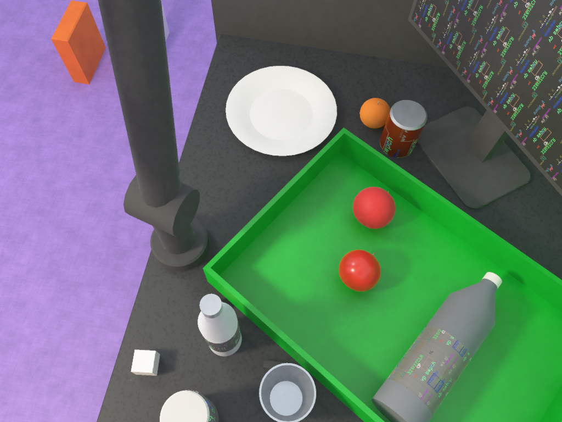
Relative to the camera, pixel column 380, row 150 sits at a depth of 41.8 inches.
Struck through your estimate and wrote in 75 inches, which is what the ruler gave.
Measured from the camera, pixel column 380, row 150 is 75 inches away.
